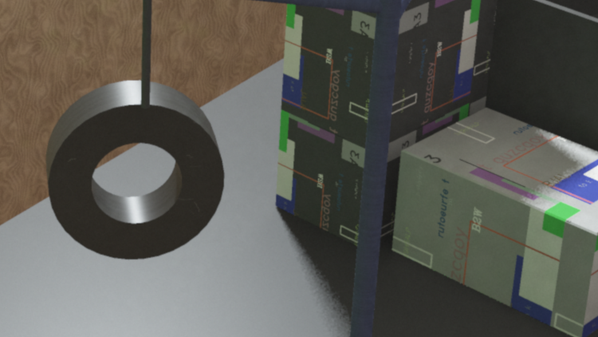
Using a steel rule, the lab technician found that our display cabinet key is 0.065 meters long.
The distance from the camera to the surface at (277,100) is 1.054 meters.
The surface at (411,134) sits 0.898 meters from the camera.
